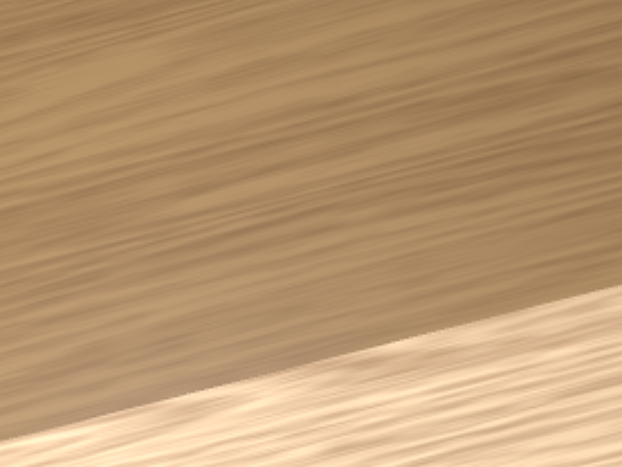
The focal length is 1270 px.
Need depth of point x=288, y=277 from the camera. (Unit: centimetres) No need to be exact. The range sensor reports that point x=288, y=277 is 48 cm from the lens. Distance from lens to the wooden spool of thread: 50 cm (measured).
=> 48
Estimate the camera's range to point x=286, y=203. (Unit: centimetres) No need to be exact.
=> 50
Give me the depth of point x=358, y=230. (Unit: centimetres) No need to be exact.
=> 48
